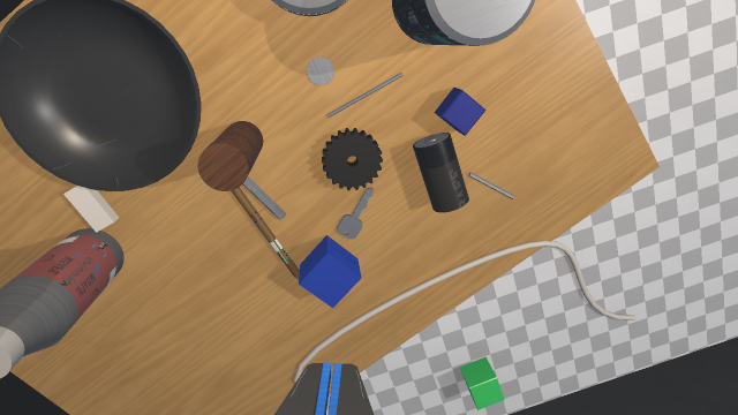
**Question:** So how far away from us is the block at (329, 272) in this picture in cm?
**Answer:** 39.4

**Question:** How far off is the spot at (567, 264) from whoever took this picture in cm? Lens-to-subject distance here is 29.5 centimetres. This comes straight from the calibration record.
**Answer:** 29.5

